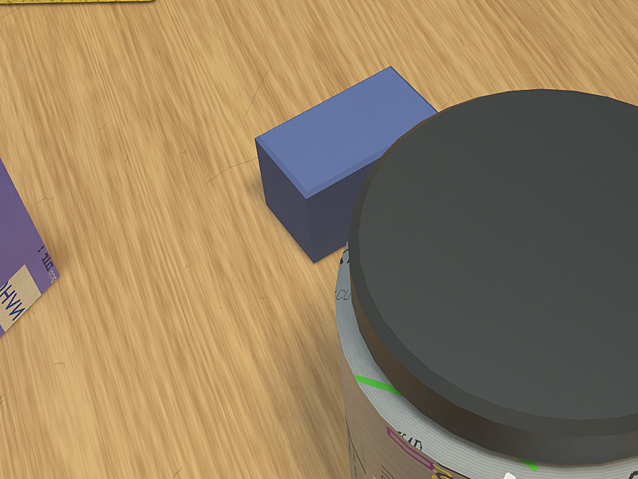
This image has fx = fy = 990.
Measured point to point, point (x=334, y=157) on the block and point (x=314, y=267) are 40 mm apart.
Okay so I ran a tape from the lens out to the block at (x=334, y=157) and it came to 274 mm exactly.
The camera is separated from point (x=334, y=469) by 257 mm.
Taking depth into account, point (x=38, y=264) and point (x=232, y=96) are 91 mm apart.
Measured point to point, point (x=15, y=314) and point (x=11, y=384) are 21 mm apart.
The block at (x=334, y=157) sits 274 mm from the camera.
